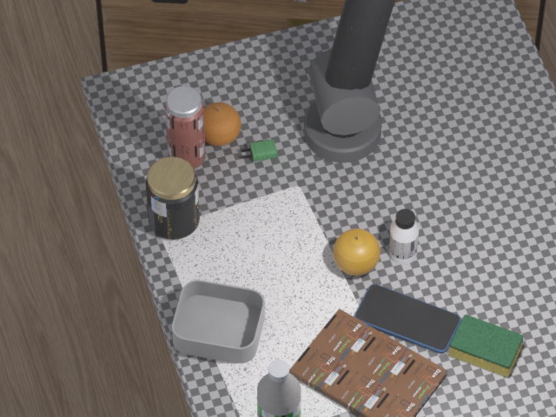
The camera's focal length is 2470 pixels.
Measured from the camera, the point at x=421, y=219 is 3.9 m away.
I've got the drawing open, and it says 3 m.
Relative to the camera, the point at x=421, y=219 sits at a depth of 3 m.
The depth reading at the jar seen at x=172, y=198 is 2.91 m.
